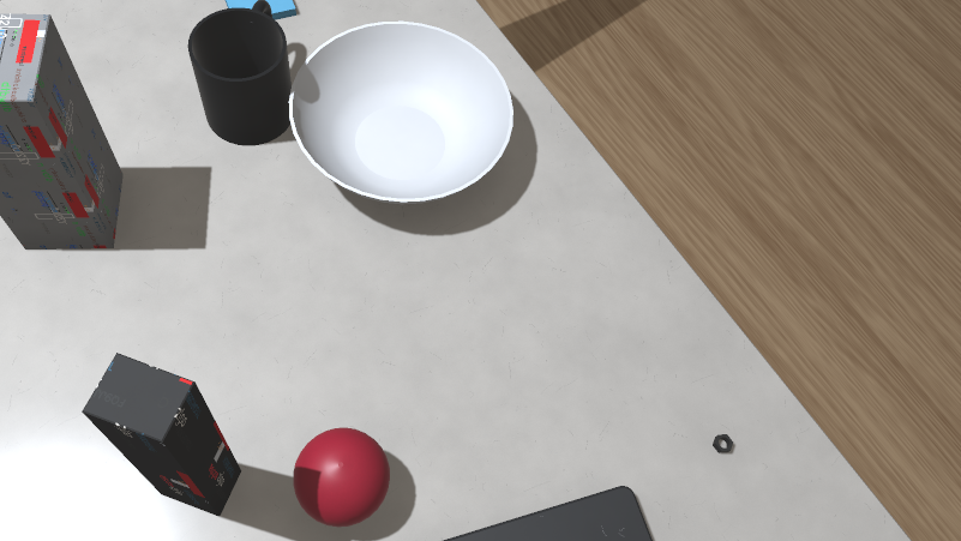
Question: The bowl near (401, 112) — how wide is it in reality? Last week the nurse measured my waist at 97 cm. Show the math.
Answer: Distance ≈ 72.4 cm
Opposite edges: (289, 112), (512, 112)
Span in pixels = 512 - 289 = 223 px
Focal length ≈ 850 px
True span = distance × span in pixels / focal length = 72.4 × 223 / 850 = 19.0 cm
